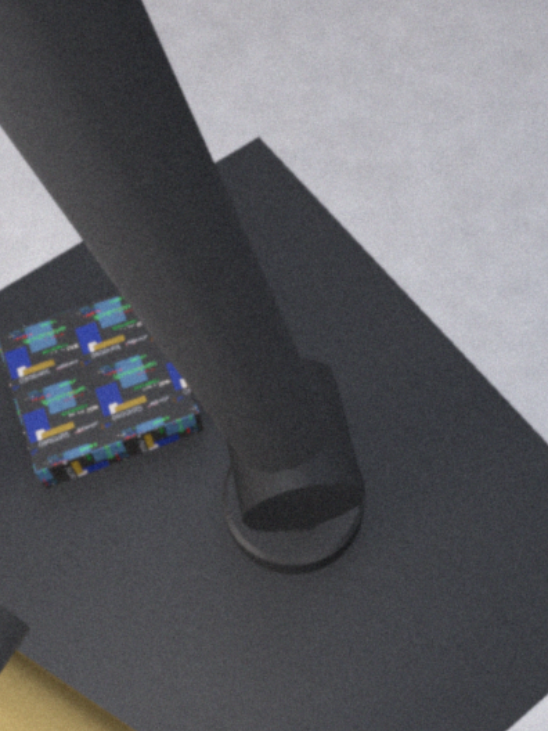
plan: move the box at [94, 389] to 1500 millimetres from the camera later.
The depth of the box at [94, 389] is 875 millimetres.
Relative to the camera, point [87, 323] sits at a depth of 904 millimetres.
